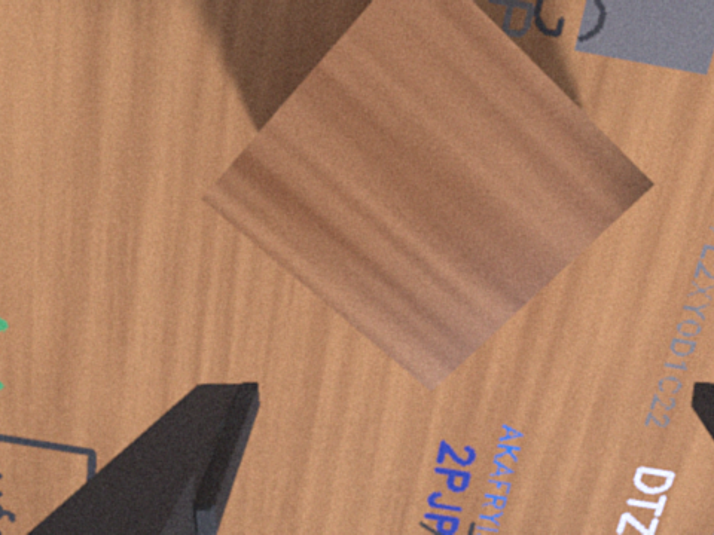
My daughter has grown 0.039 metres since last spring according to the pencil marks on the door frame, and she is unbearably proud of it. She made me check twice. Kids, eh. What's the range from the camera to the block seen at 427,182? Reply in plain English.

Looks like 0.11 metres.

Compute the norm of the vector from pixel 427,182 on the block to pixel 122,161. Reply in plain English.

Looks like 0.074 metres.

